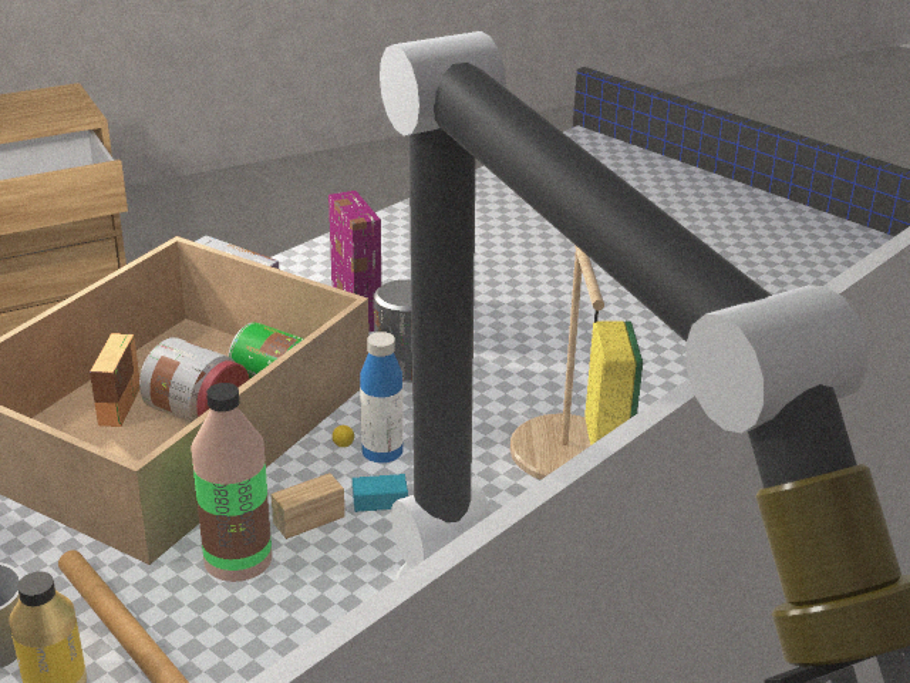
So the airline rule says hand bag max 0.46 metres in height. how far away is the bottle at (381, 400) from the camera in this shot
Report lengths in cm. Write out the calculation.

Physical size ≈ 4.4 cm
Edge pixels: (361, 396), (401, 396)
Size in the image = 401 − 361 = 40 px
Focal length ≈ 1280 px
Depth = focal length × physical size / size in the image = 1280 × 4.4 / 40 = 140.8 cm
